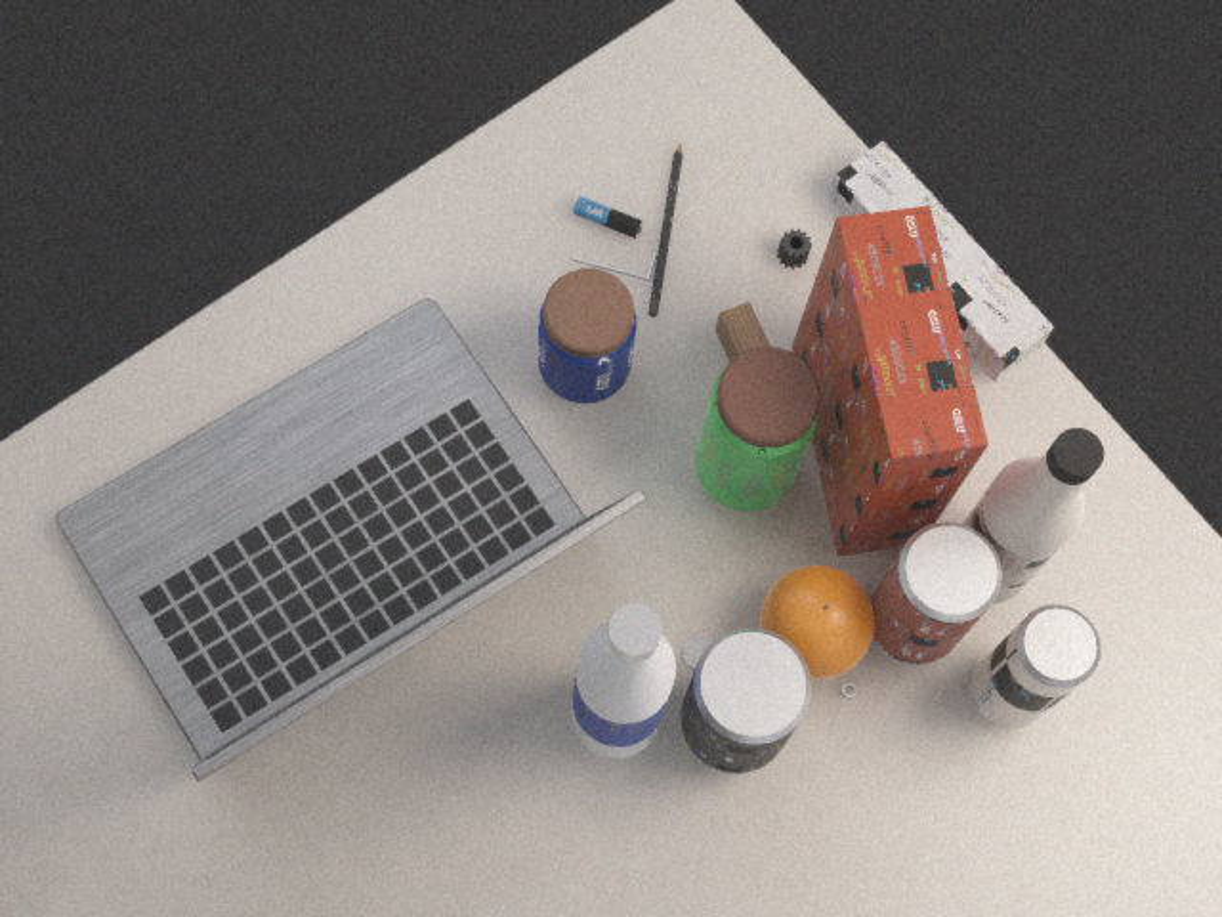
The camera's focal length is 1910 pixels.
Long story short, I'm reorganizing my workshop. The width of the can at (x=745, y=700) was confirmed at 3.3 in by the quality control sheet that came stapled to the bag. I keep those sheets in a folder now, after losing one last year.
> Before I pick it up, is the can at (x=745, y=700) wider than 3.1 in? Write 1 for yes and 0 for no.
1
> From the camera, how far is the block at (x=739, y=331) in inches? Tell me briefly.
Depth: 62 in.
